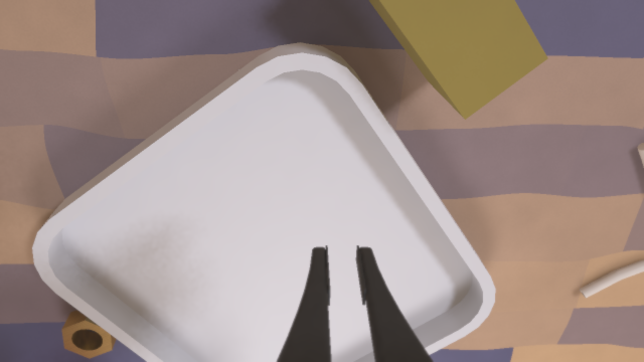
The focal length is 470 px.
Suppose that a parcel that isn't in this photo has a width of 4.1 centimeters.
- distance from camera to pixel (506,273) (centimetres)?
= 28.7
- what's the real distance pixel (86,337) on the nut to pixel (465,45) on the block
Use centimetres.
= 25.8
